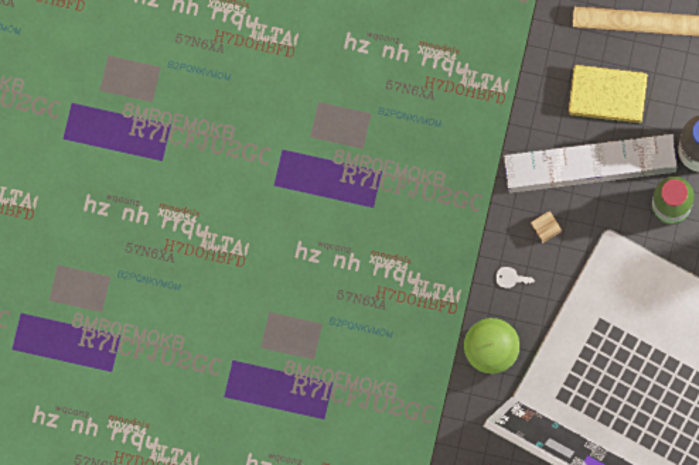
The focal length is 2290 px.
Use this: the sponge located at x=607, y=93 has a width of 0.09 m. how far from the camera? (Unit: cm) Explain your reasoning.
Real span ≈ 9.0 cm (given)
Edge pixels: (572, 90), (643, 99)
Span in the image = sqrt((643 - 572)^2 + (99 - 90)^2) = 72 px
Distance = focal length * real span / span in the image = 2290 * 9.0 / 72 = 286.2 cm
